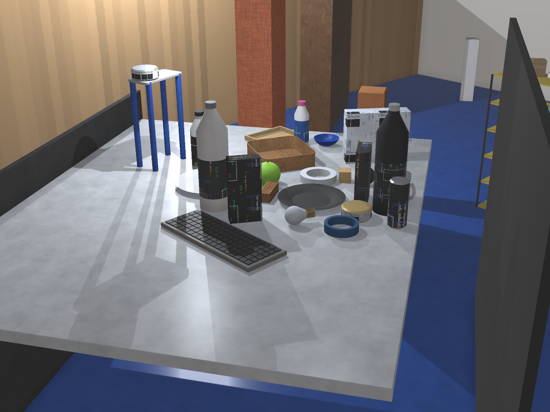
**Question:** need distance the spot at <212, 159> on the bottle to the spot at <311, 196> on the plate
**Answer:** 0.3 m.

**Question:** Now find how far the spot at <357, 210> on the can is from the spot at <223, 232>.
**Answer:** 0.4 m.

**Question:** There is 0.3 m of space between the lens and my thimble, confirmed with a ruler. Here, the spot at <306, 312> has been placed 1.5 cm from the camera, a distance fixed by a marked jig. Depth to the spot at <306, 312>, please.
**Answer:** It looks closer to 1.5 m, so I'd double-check that 1.5 cm.

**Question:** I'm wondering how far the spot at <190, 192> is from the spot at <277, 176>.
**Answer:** 0.3 m.

